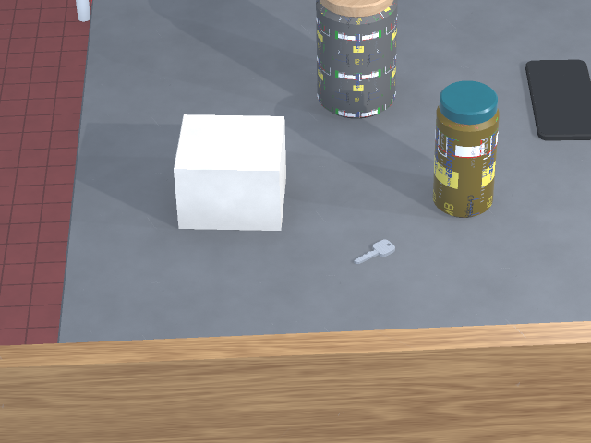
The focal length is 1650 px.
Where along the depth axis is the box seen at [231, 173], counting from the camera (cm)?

161.4

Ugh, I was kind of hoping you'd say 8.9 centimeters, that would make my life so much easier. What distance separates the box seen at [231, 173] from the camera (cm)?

161.4

